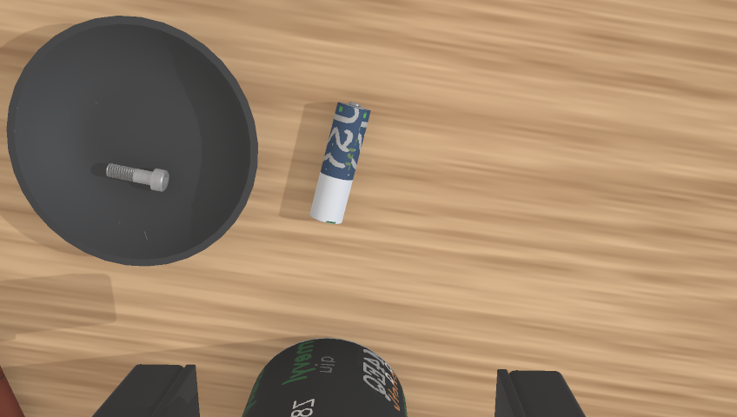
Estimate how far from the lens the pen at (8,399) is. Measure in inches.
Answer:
~10.2 inches
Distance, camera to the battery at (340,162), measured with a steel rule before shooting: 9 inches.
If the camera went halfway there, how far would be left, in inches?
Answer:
4.5 inches
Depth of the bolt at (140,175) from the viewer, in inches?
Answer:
~9.1 inches
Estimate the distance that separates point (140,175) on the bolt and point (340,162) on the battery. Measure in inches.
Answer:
~3.3 inches
